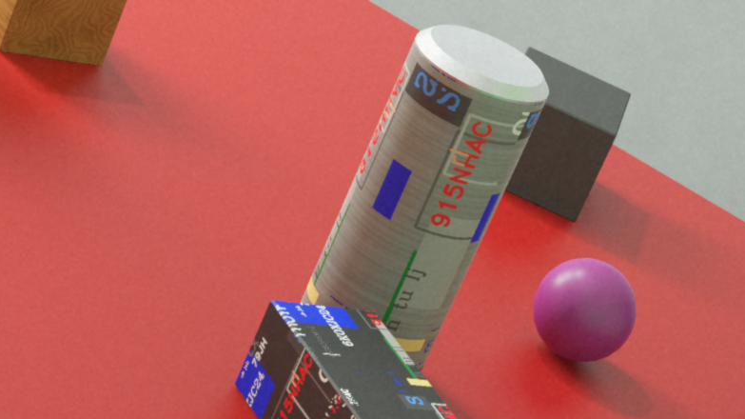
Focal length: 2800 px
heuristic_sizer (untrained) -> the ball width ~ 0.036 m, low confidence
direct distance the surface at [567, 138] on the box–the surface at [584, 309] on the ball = 0.165 m
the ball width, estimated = 0.042 m
